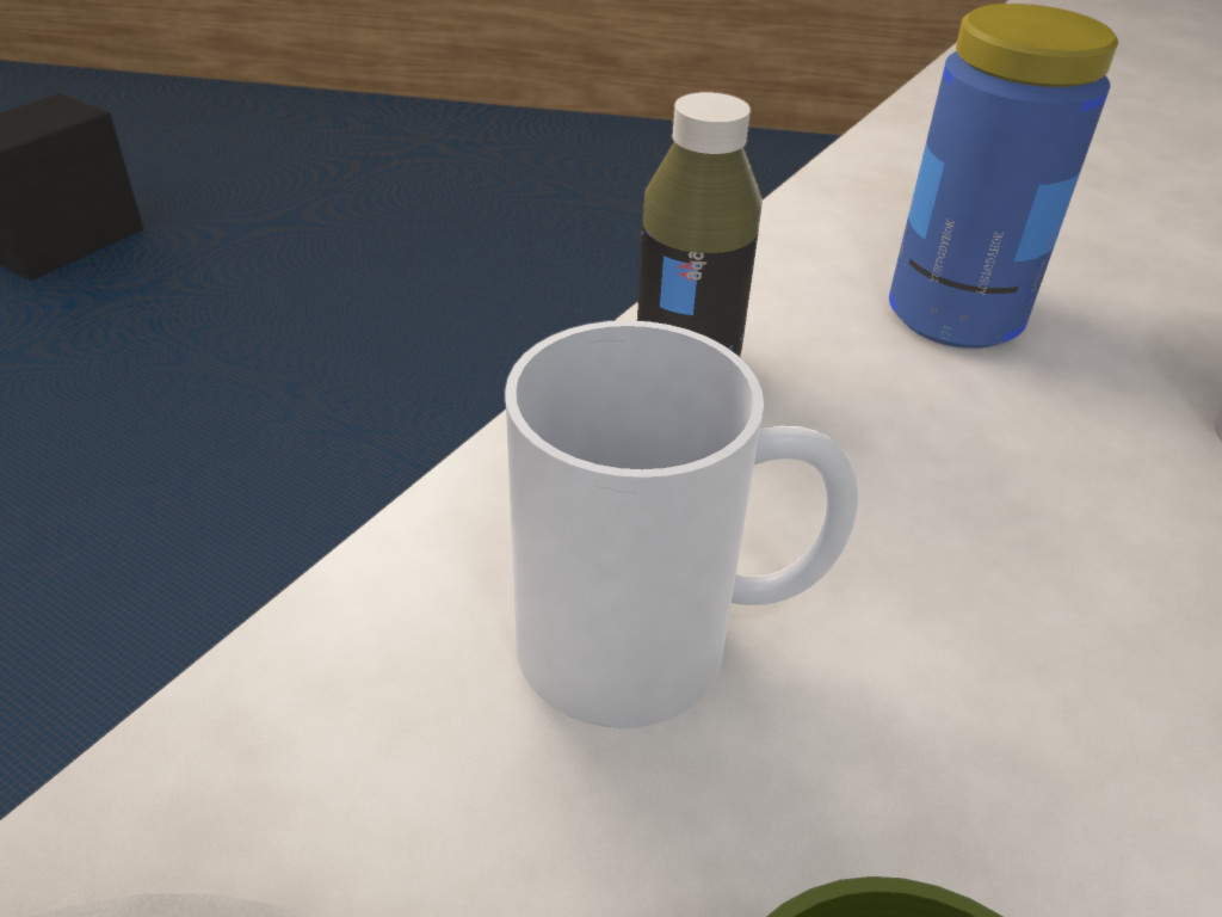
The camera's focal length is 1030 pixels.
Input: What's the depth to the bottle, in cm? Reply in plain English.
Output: Depth: 41.7 cm.
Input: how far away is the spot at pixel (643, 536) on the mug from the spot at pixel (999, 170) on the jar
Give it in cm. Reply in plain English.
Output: Somewhere around 27.6 cm.
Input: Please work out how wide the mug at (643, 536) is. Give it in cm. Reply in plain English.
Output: 10.8 cm, roughly.
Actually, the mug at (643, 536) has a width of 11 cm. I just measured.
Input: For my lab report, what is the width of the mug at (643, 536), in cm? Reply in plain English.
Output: 11 cm
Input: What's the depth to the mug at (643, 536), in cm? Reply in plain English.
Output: The camera is 28.5 cm from the mug at (643, 536).
